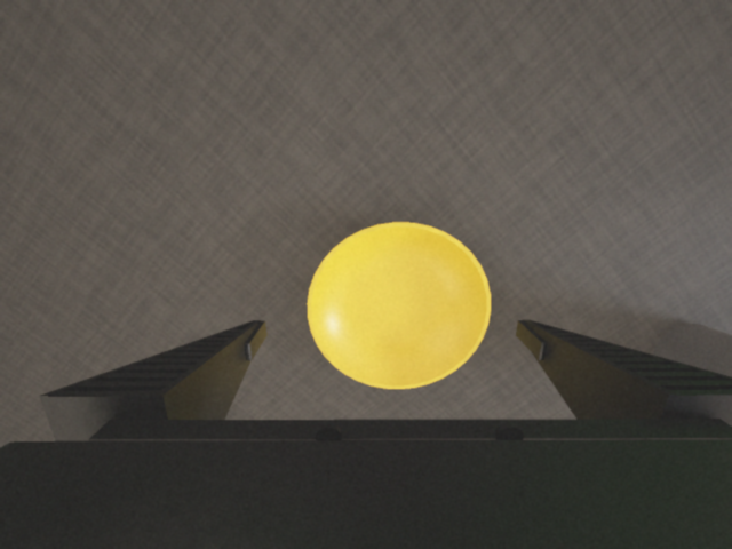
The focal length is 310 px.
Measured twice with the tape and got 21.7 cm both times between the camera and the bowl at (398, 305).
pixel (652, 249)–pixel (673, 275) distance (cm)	2.5
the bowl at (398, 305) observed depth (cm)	21.7
